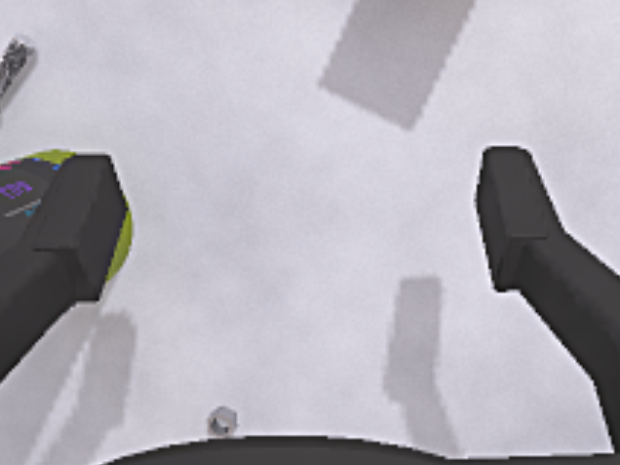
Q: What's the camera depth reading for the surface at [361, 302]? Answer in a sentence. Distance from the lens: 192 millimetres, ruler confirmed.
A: The distance from the camera to the surface at [361, 302] is 192 millimetres.
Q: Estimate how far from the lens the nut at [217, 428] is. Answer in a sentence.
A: The camera is separated from the nut at [217, 428] by 214 millimetres.
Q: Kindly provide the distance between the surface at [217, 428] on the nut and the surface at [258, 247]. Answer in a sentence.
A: Between the surface at [217, 428] on the nut and the surface at [258, 247], the distance is 59 millimetres.
